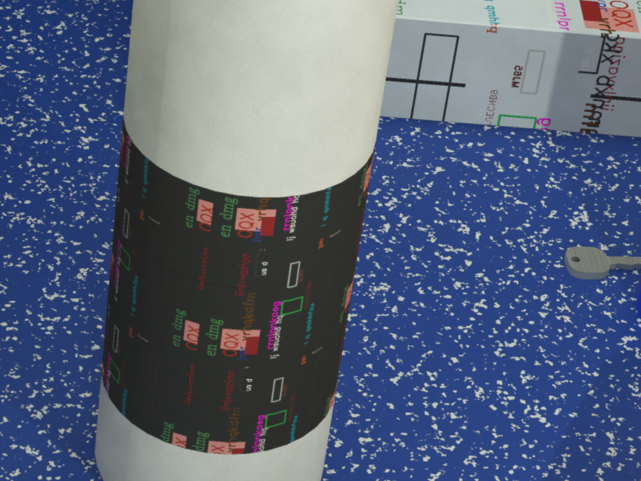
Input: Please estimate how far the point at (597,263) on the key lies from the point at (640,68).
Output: approx 114mm
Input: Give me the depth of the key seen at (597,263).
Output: About 1071mm from the camera.
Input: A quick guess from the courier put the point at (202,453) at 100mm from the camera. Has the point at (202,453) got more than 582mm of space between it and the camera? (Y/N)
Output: Y
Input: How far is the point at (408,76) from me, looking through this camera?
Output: 1135mm or so.
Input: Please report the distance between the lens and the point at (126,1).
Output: I'd say 1203mm.
